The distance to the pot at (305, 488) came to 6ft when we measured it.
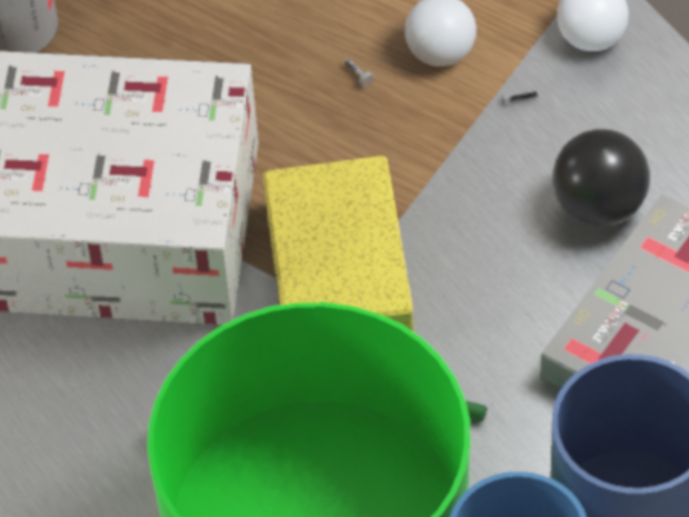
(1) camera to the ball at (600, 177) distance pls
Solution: 6.2ft
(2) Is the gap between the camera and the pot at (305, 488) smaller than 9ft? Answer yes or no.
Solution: Yes
